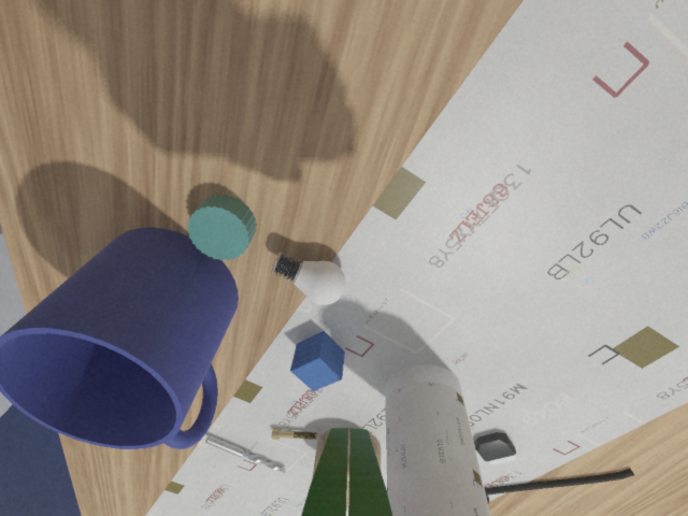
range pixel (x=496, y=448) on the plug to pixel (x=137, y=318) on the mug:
27.9 cm
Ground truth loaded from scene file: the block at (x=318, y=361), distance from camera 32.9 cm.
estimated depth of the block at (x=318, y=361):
32.9 cm
